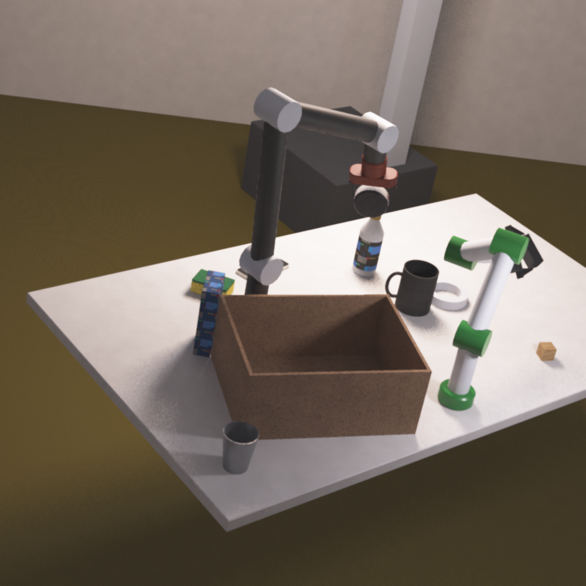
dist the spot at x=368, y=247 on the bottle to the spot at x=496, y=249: 0.54m
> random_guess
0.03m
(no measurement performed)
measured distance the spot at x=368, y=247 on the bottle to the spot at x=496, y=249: 0.54m
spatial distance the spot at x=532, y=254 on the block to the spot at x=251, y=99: 2.78m
